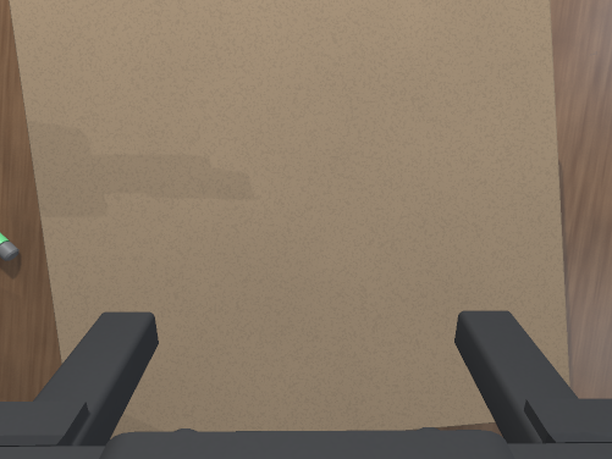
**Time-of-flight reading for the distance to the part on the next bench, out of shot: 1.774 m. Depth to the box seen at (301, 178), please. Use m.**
That's 0.197 m.

